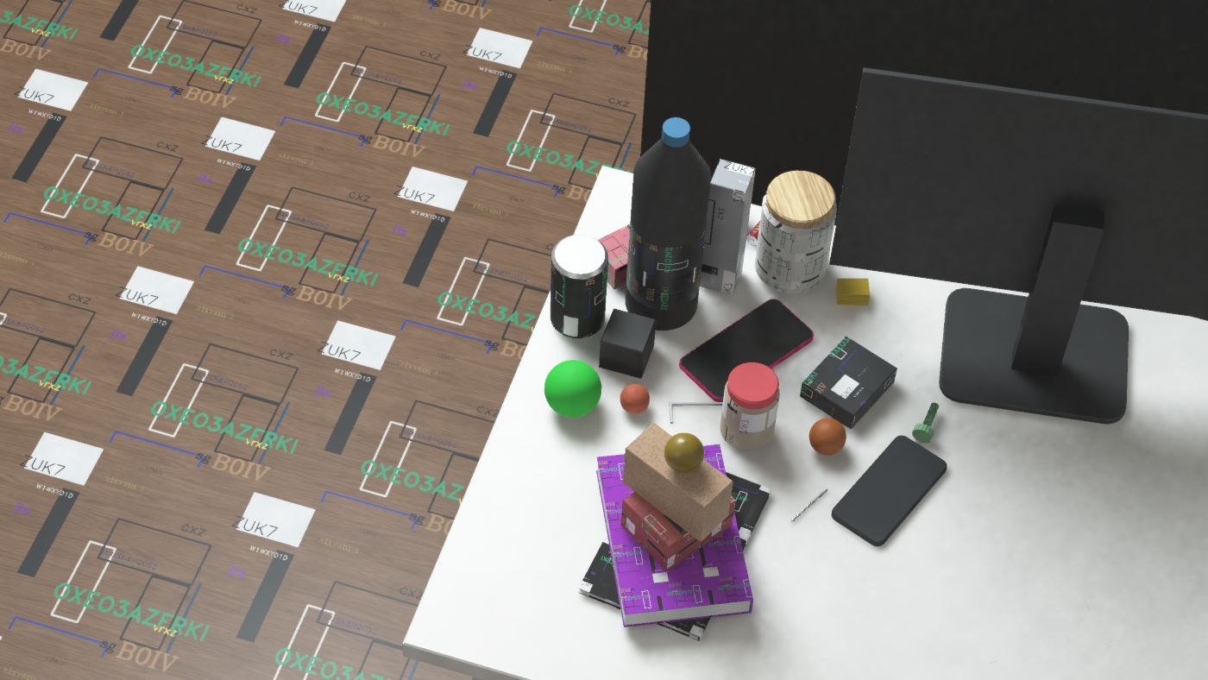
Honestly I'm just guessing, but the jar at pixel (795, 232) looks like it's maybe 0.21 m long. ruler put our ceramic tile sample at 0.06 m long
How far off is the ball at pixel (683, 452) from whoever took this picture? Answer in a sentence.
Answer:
Seen from the camera, the ball at pixel (683, 452) lies at a depth of 2.45 m.
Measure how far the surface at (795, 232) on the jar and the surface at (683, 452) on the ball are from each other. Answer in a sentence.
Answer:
Measured in 3D, the distance from the surface at (795, 232) on the jar to the surface at (683, 452) on the ball is 0.41 m.
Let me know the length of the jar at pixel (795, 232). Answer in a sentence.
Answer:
The span of the jar at pixel (795, 232) along its longest direction is 0.15 m.
